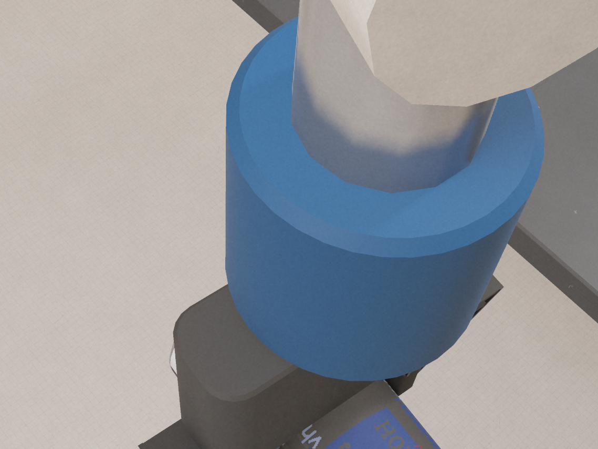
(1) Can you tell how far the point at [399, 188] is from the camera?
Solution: 21.3 cm
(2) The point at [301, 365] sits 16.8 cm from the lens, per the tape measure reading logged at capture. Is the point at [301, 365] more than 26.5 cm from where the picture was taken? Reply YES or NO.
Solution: NO
